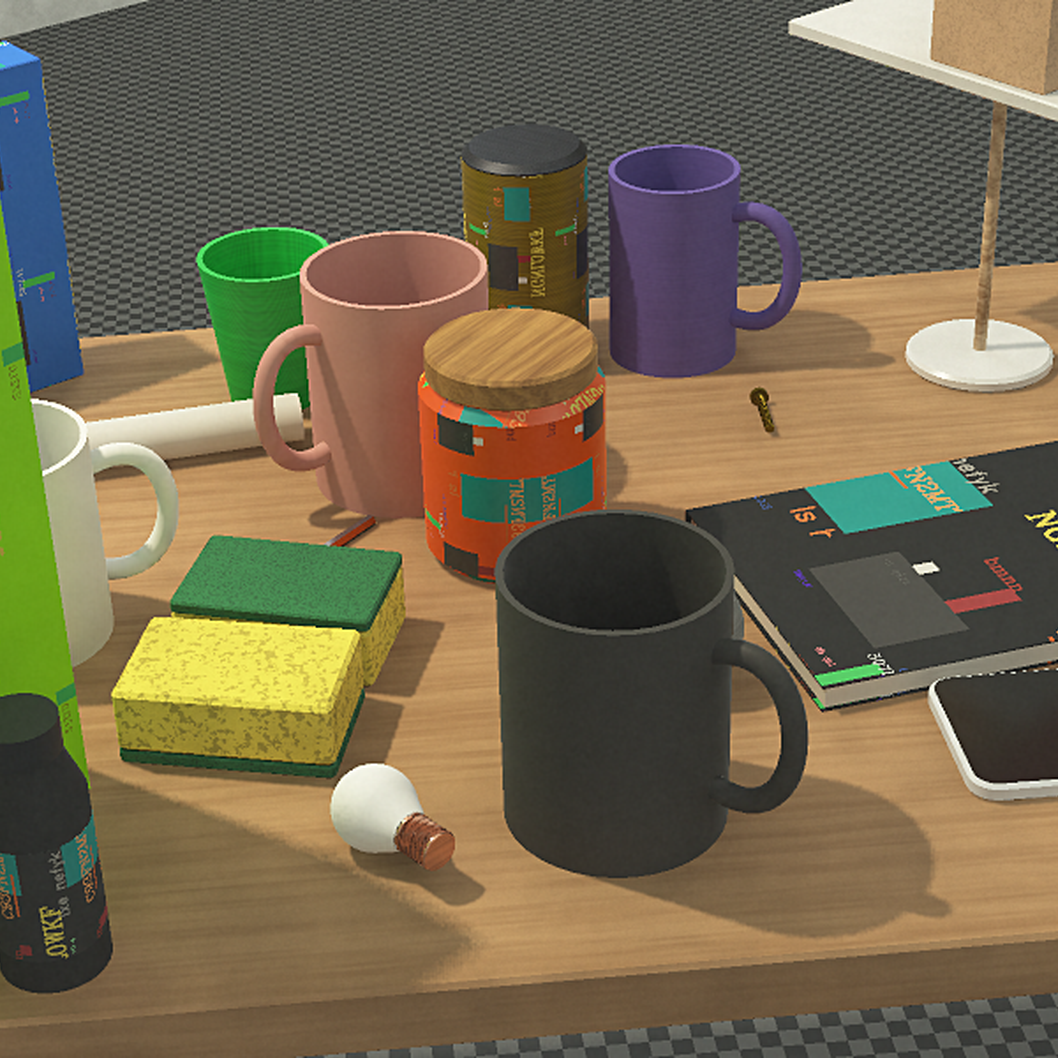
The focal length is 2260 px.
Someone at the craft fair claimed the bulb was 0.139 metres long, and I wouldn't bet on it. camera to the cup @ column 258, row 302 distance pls 1.154 metres
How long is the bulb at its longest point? 0.05 metres
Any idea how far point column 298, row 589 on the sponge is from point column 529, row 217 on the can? 0.287 metres
